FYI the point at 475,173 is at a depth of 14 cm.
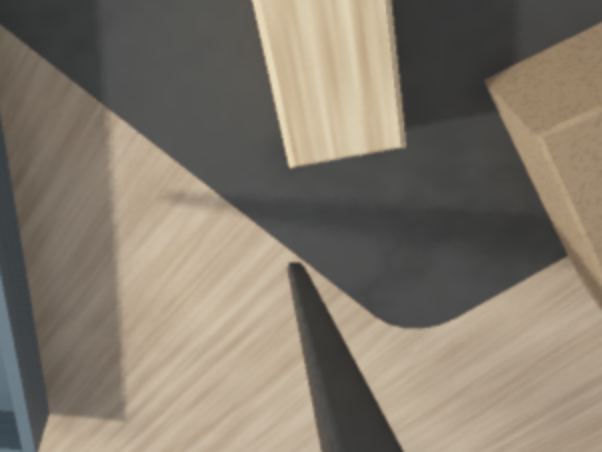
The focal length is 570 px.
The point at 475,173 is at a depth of 14 cm.
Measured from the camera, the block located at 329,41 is 10 cm away.
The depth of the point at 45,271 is 15 cm.
